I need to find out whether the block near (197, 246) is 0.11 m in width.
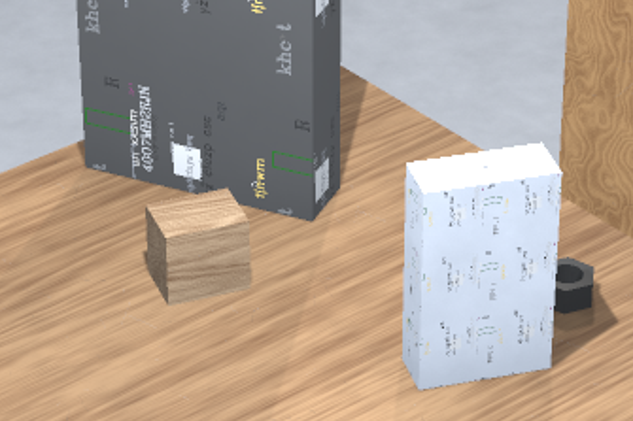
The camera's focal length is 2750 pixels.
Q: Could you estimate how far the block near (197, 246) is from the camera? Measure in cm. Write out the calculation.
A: Physical size ≈ 7.8 cm
Endpoints: (147, 257), (249, 236)
Size in the image = √((249 - 147)² + (257 - 236)²) = 104 px
Distance = focal length × physical size / size in the image = 2750 × 7.8 / 104 = 206.2 cm
